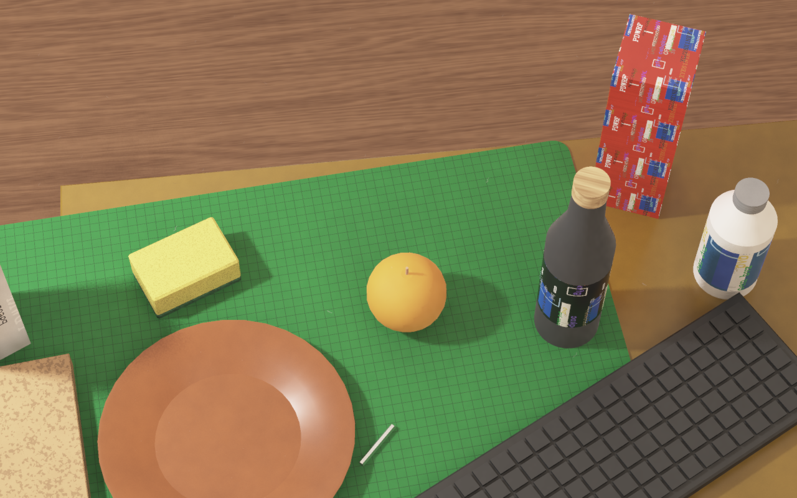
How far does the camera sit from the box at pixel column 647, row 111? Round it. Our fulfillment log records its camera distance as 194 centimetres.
194 centimetres
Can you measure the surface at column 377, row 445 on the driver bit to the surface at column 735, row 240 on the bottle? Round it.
48 centimetres
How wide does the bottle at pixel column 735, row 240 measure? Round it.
8 centimetres
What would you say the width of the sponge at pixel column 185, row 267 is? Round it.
12 centimetres
